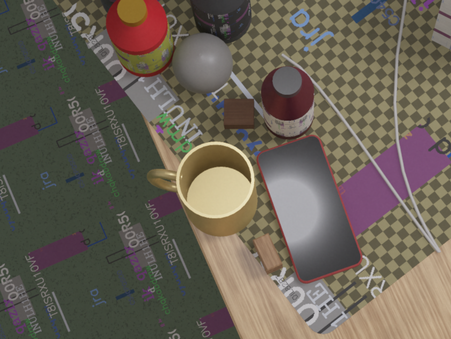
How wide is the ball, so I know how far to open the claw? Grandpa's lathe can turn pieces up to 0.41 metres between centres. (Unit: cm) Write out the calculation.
Distance ≈ 168.2 cm
Edge pixels: (172, 63), (232, 63)
Apparent size = 232 - 172 = 60 px
Focal length ≈ 1550 px
Actual size = distance × apparent size / focal length = 168.2 × 60 / 1550 = 6.5 cm
